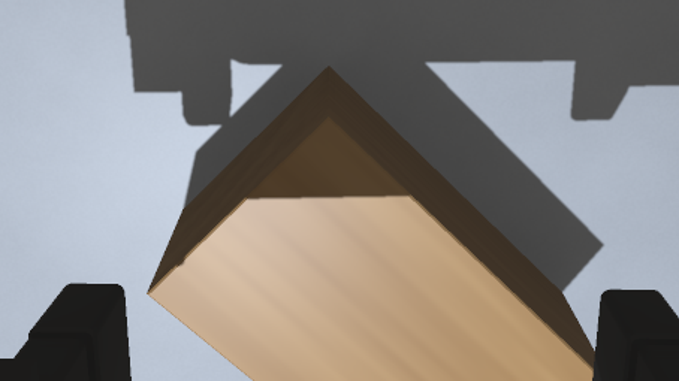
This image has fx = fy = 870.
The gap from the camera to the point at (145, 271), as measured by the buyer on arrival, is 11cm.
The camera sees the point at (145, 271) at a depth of 11cm.
